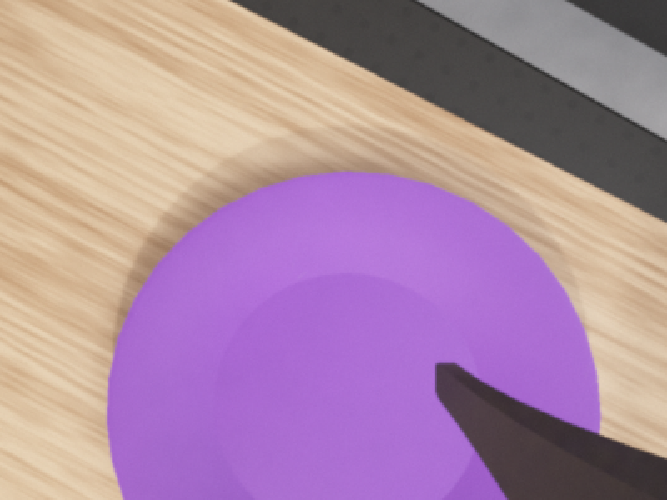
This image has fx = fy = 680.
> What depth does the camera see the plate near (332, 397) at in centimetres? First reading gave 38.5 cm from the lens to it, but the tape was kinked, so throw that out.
~30.7 cm.
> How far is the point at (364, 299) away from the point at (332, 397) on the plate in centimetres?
~4.6 cm.
